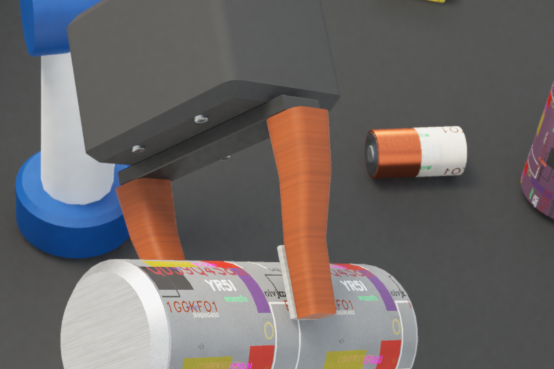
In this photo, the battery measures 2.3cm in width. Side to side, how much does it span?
No need to estimate: it's 2.3cm.
